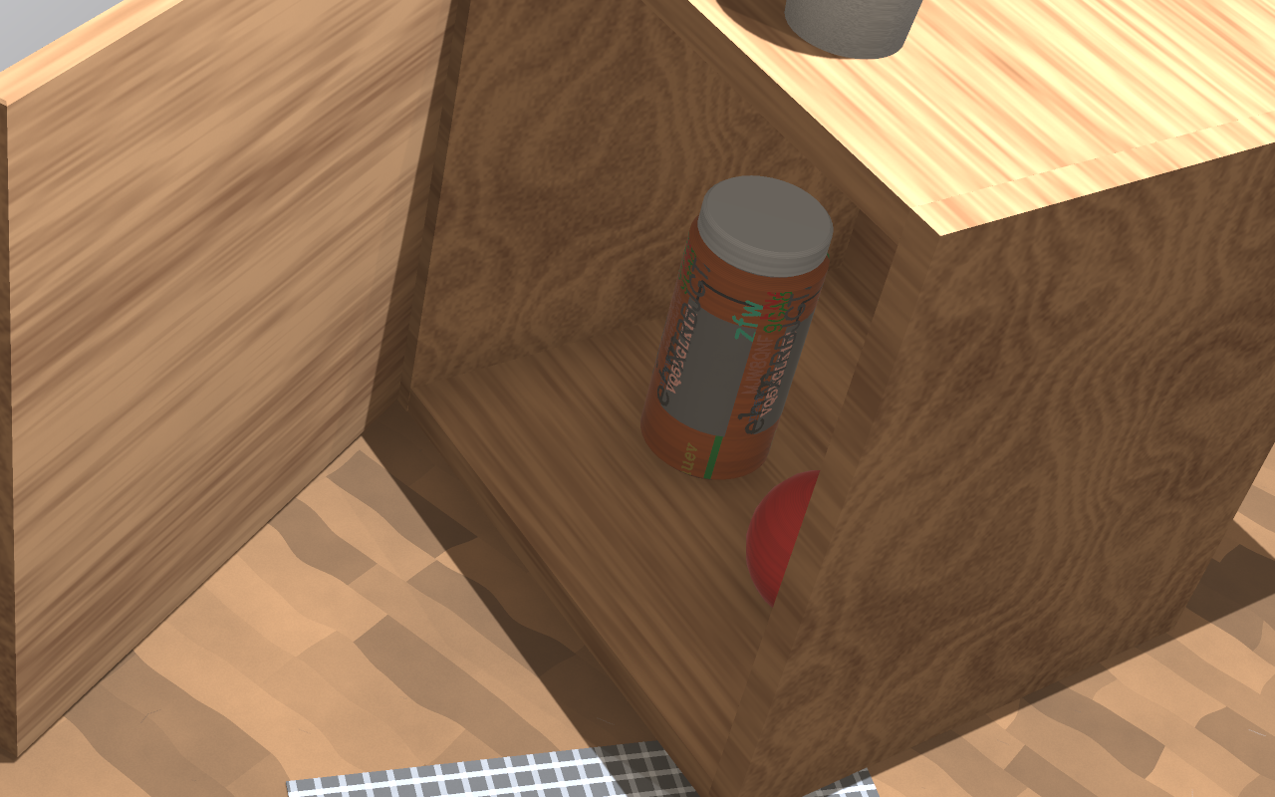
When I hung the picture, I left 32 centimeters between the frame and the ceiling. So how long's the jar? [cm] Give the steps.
Depth ~ 101.1 cm
Edge pixels: (694, 475), (778, 179)
Size in pixels = sqrt((778 - 694)**2 + (475 - 179)**2) = 308 px
Focal length ~ 2040 px
Actual size = depth * size in pixels / focal length = 101.1 * 308 / 2040 = 15.3 cm
